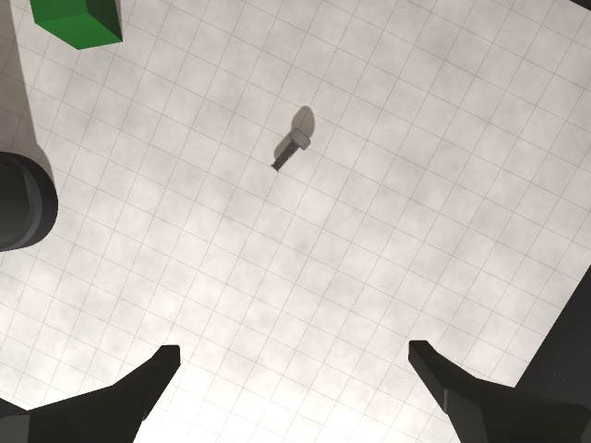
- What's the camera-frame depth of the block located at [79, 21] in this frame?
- 22.4 cm
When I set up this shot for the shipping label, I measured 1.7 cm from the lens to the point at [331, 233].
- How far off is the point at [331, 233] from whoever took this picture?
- I think there's been a mix-up: it looks like 26.9 cm, not 1.7 cm.
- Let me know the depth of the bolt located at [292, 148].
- 24.9 cm
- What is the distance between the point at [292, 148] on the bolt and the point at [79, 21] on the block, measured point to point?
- 18.7 cm
